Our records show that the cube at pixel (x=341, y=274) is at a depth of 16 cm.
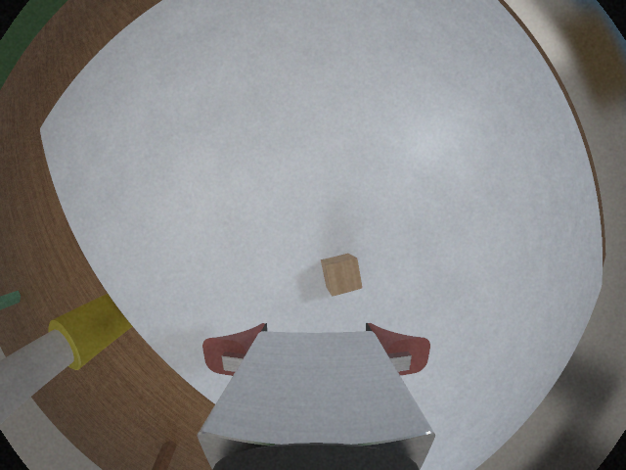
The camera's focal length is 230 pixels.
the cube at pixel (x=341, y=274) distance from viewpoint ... 16 cm
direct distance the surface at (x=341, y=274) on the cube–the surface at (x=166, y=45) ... 29 cm
